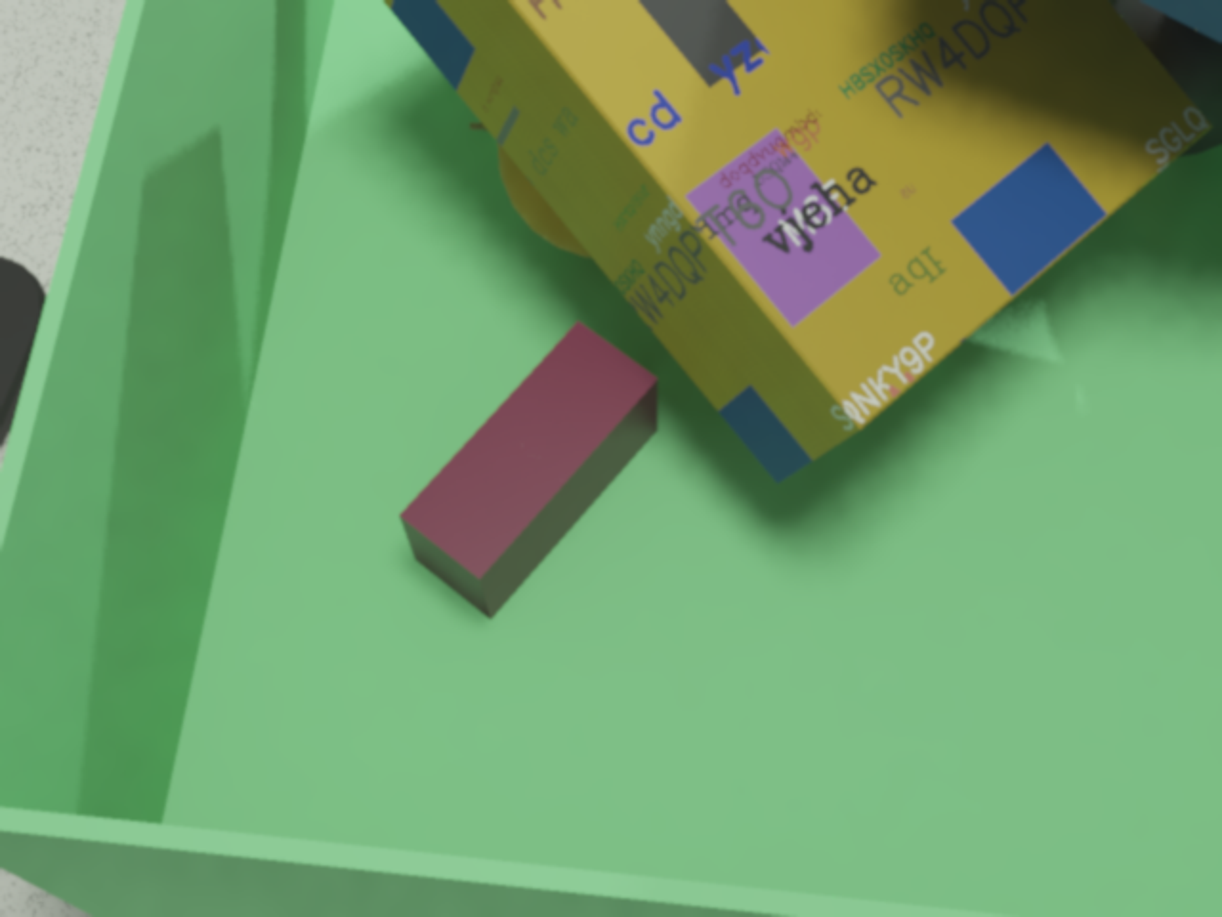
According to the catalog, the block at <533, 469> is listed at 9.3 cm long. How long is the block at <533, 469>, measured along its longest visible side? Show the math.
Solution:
Physical size ≈ 9.3 cm (given)
So the length is 9.3 cm.
